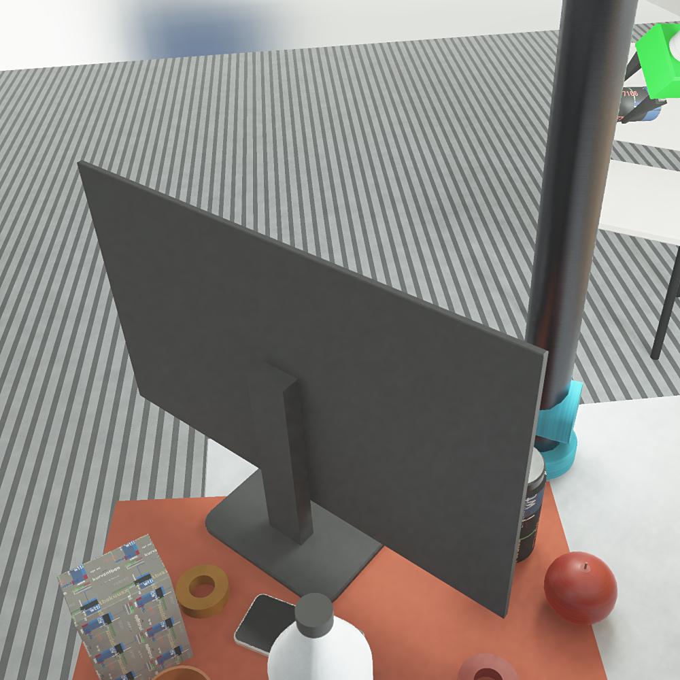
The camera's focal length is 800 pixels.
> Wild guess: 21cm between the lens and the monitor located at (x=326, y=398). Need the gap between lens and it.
The distance between the lens and the monitor located at (x=326, y=398) is 86.7cm.
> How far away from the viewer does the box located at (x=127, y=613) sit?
The camera sees the box located at (x=127, y=613) at a depth of 83cm.
